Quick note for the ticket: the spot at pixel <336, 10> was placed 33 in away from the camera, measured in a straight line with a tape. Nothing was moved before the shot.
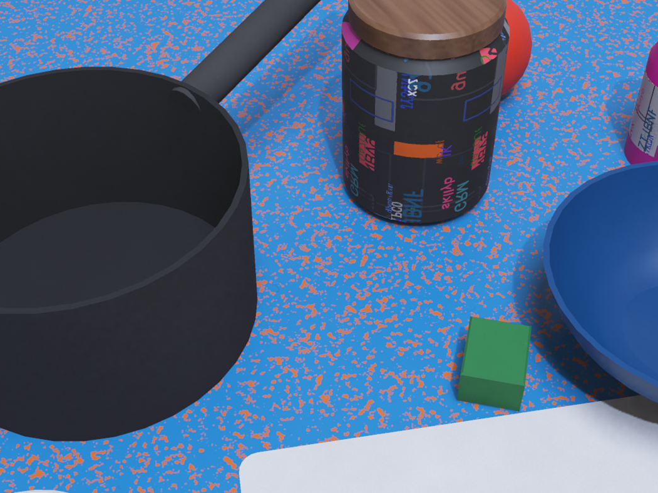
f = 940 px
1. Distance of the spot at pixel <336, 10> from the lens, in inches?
33 in
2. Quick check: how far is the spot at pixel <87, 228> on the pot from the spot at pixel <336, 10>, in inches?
13 in
